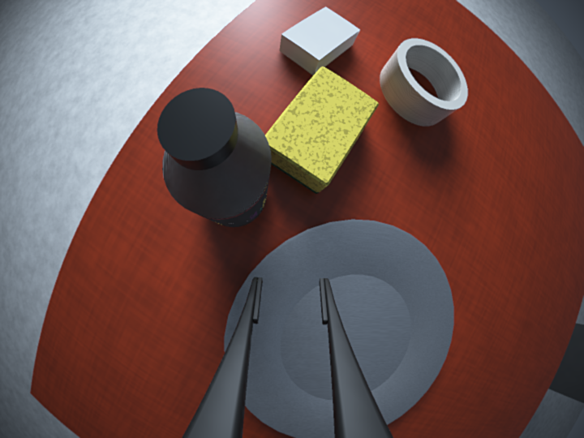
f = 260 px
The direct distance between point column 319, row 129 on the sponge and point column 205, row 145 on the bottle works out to 0.14 m.
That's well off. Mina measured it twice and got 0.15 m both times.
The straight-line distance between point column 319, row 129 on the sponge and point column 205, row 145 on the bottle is 0.15 m.
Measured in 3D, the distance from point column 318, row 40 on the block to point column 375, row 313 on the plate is 0.3 m.
